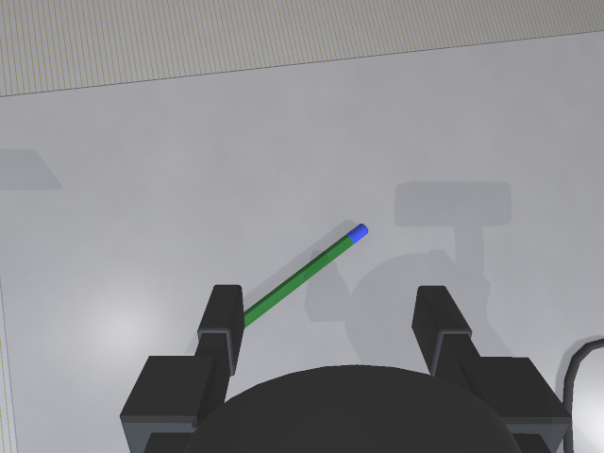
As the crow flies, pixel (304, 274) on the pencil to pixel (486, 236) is 0.15 metres.
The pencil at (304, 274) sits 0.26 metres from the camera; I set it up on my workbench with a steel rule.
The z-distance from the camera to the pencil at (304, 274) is 0.26 metres.
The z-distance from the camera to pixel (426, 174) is 0.29 metres.
